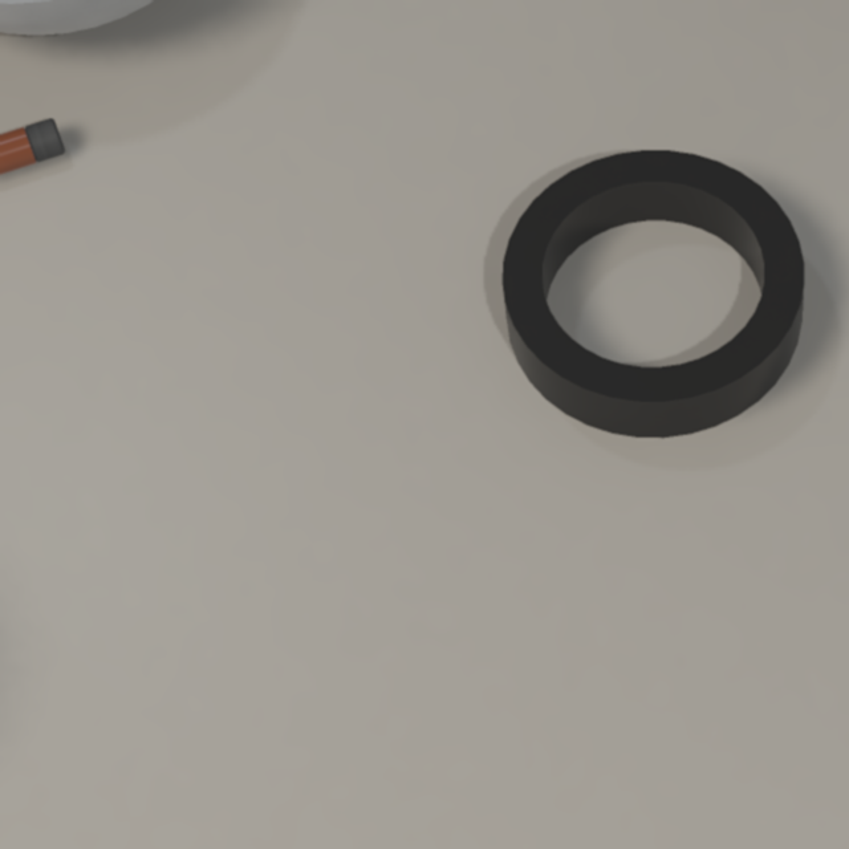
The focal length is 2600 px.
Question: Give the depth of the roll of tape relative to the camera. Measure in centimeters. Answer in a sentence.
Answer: I'd say 91.5 centimeters.

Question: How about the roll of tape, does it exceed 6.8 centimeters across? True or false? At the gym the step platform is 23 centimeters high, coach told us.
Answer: True.

